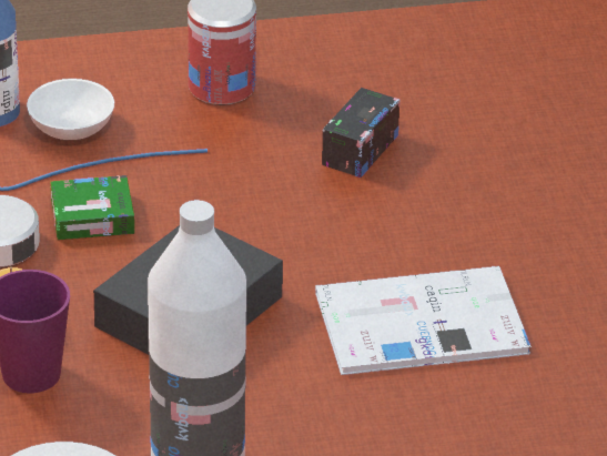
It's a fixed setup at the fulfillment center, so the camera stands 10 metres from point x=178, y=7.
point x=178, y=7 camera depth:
10 metres
